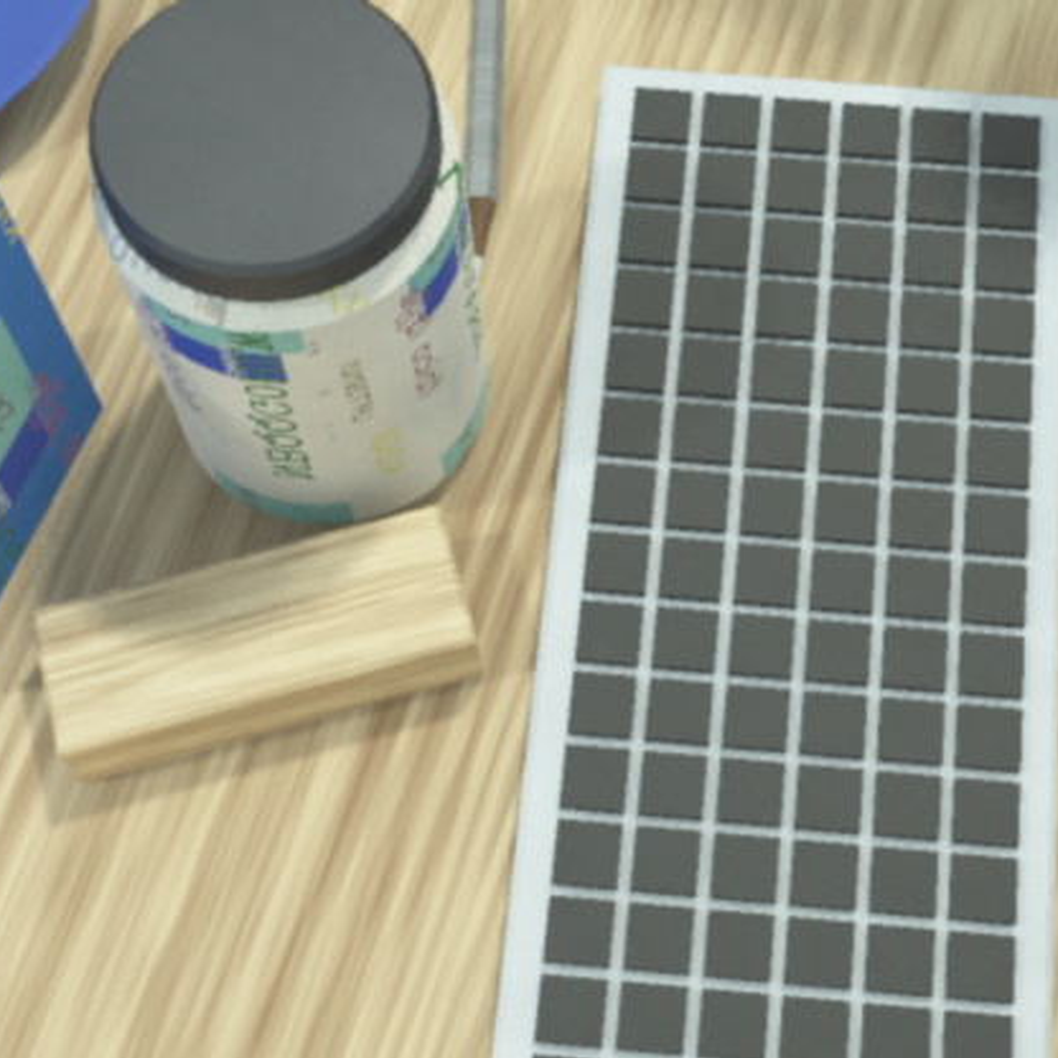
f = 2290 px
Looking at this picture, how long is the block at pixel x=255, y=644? 104 millimeters
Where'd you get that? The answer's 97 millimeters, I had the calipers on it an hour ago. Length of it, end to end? 97 millimeters
